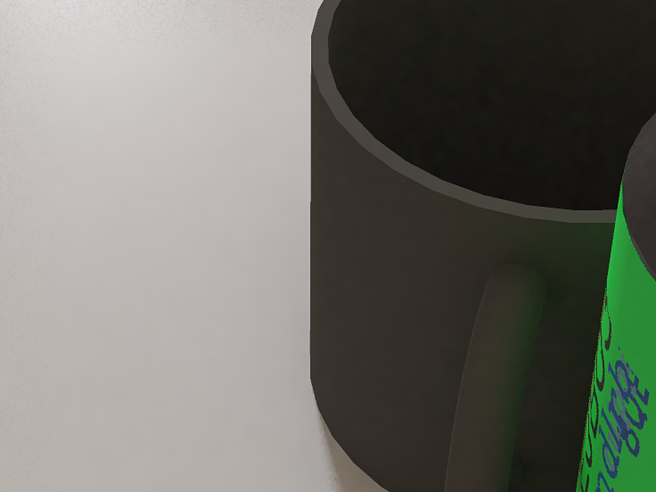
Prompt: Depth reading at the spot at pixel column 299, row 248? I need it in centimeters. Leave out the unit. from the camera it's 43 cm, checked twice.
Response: 43

